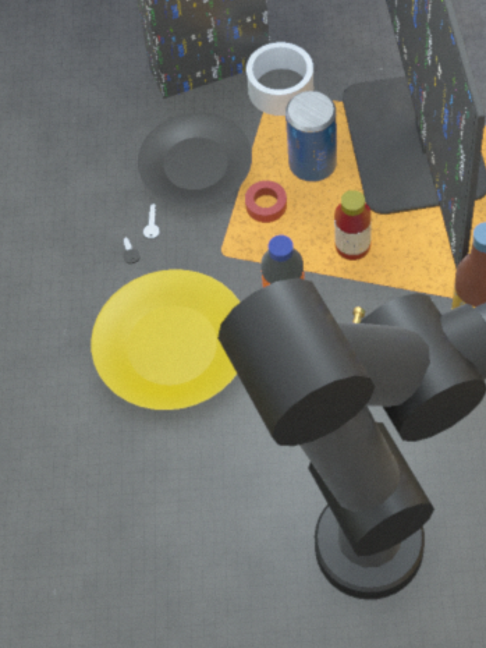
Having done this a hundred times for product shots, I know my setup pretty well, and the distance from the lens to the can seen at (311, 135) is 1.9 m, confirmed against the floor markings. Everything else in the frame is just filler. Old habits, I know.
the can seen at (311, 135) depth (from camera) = 1.9 m.
